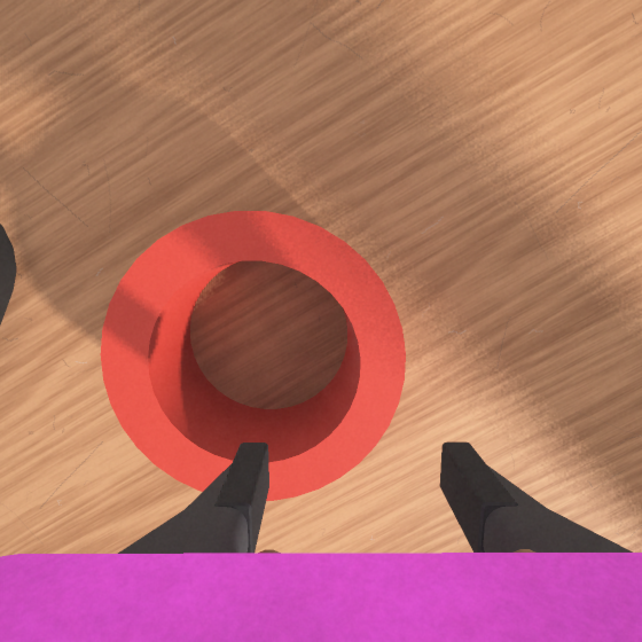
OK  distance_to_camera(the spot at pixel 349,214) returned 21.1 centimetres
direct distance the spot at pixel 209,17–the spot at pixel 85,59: 6.6 centimetres
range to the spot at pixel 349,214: 21.1 centimetres
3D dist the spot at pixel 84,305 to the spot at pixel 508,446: 27.2 centimetres
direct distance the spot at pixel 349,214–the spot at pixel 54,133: 16.1 centimetres
